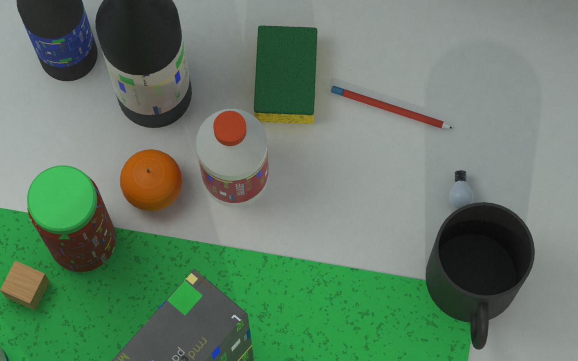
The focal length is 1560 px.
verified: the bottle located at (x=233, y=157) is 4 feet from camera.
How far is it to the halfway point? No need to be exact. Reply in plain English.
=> It works out to 2 feet.
